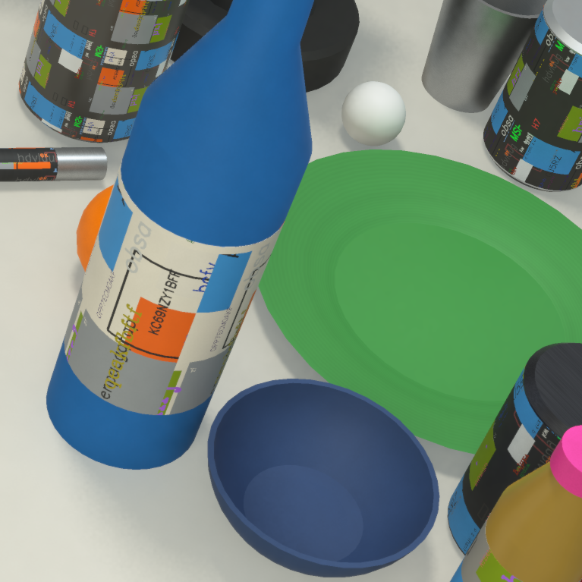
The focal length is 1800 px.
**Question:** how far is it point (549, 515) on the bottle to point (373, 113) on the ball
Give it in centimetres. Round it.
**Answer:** Somewhere around 40 cm.

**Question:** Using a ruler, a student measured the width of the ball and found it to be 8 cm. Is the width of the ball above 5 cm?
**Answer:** yes

